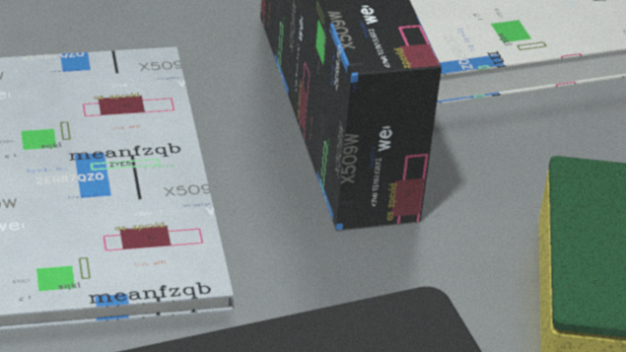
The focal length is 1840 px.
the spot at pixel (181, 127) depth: 34.9 inches
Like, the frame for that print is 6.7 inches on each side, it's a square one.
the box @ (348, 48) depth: 31.7 inches
